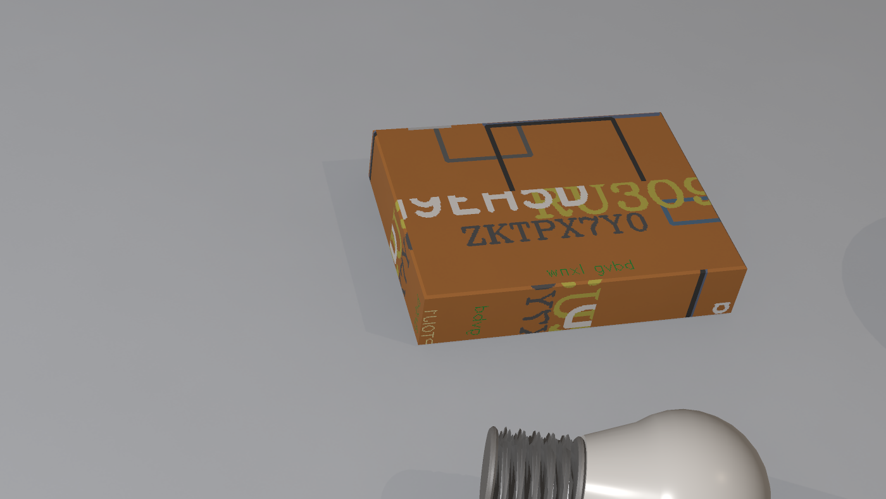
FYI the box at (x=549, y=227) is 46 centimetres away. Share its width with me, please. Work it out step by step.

Distance from the camera ≈ 46.0 cm (your figure)
Edge pixels: (387, 238), (711, 205)
Apparent span = √((711 - 387)² + (238 - 205)²) = 326 px
Focal length ≈ 1330 px
Real span = distance from the camera · apparent span / focal length = 46.0 · 326 / 1330 = 11.3 cm
